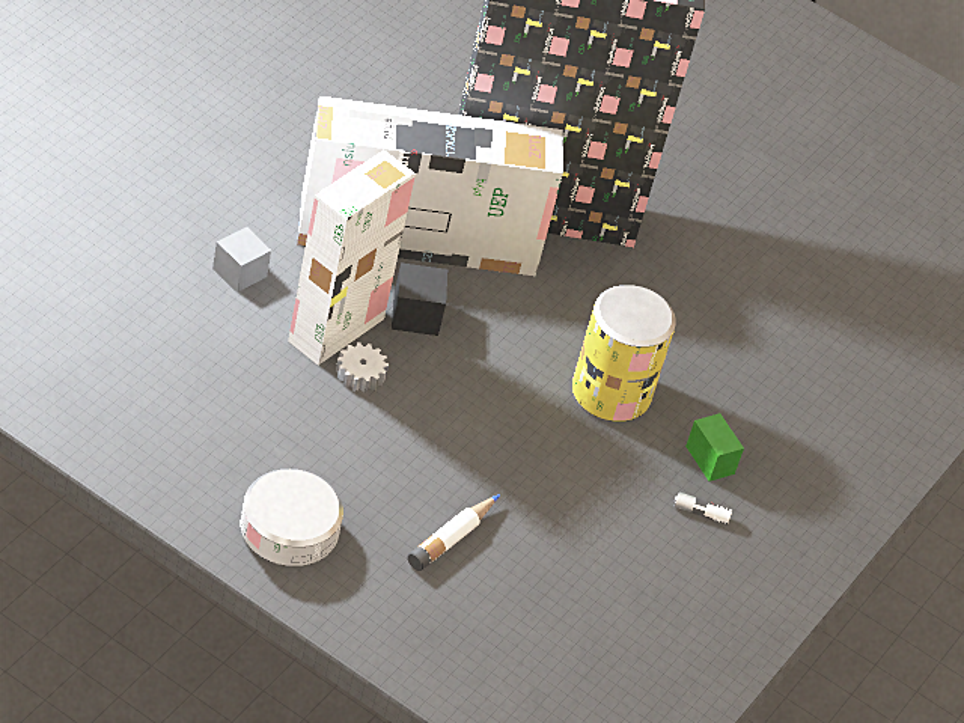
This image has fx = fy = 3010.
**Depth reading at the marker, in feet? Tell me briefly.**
The depth is 8.5 feet.

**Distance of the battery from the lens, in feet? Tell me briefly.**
8.7 feet.

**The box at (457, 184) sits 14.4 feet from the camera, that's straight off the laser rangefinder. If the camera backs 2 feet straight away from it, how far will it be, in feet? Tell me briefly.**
That comes to 16.4 feet.

